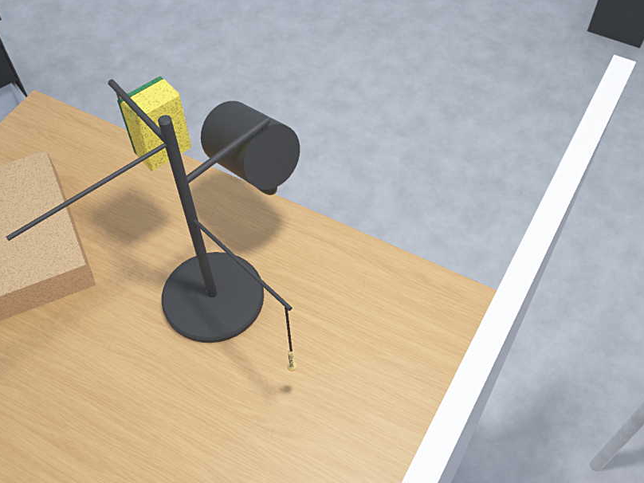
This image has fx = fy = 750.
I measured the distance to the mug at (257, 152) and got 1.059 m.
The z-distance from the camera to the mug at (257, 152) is 1.059 m.
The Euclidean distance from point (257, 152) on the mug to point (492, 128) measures 1.68 m.
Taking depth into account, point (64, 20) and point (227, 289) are 2.098 m apart.
